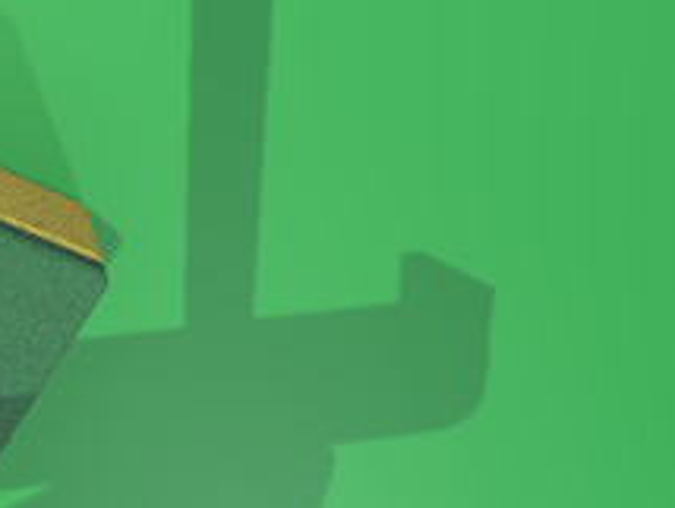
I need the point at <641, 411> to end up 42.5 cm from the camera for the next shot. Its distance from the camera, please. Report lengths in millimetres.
About 367 mm
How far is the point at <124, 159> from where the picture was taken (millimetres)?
About 255 mm
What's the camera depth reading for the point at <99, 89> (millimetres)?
About 244 mm
